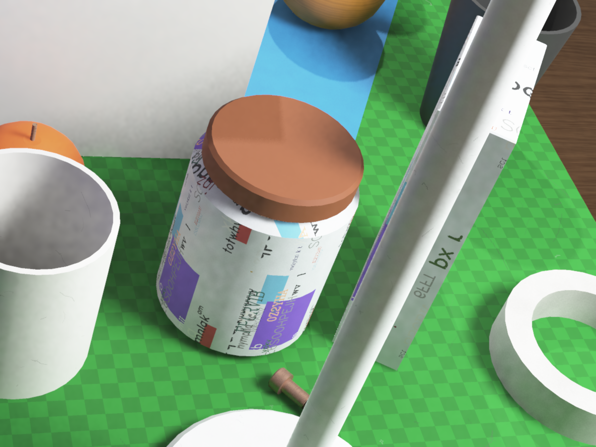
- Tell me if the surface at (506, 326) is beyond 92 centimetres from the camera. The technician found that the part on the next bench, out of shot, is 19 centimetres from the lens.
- no
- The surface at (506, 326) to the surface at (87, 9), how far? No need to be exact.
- 28 centimetres
